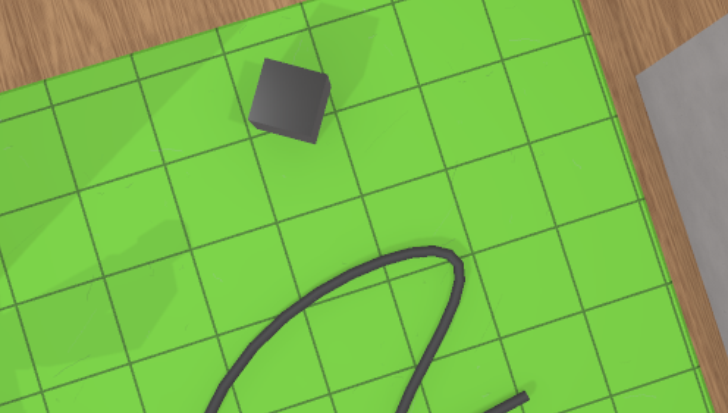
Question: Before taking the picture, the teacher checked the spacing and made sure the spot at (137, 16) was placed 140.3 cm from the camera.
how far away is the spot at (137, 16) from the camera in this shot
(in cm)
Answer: 140.3

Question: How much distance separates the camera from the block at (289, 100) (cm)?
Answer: 40.7

